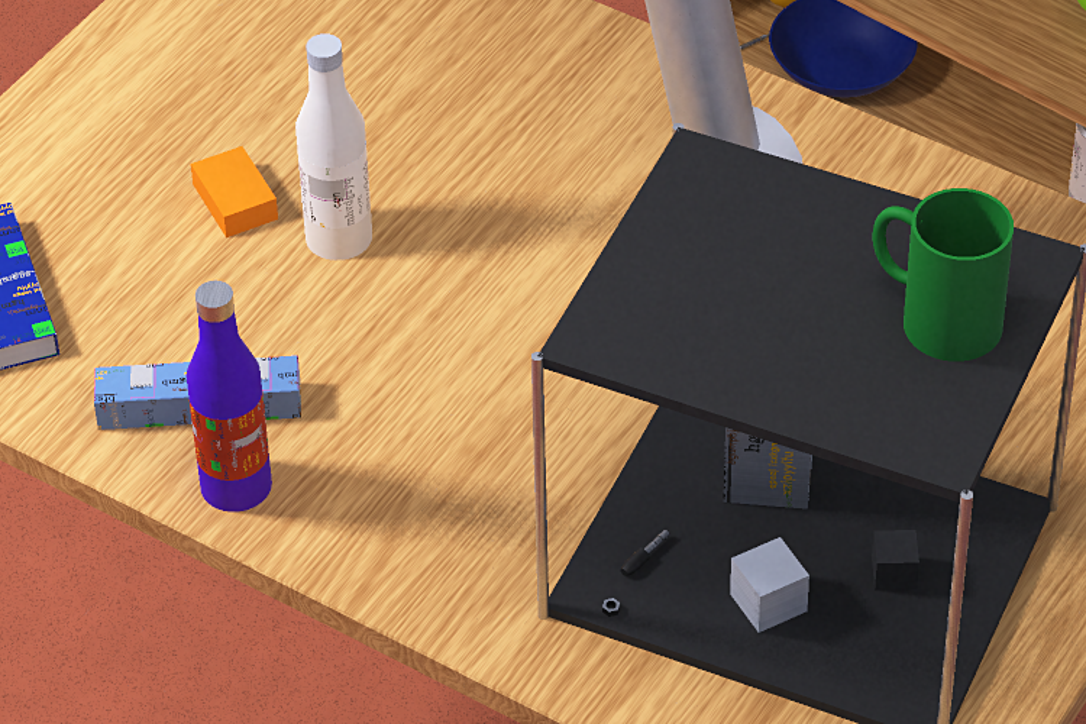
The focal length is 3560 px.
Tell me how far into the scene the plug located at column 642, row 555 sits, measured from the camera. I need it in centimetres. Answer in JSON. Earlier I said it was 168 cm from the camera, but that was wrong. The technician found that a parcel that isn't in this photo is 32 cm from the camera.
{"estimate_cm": 291}
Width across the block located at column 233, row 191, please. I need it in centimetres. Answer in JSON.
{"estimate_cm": 6}
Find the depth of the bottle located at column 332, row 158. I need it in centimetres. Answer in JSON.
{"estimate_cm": 309}
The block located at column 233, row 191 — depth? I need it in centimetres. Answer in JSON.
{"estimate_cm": 320}
